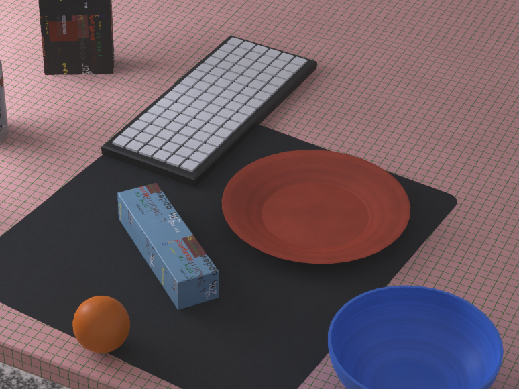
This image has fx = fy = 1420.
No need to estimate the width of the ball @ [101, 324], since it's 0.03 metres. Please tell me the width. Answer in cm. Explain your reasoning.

True size = 3.0 cm (your figure)
So the width is 3.0 cm.
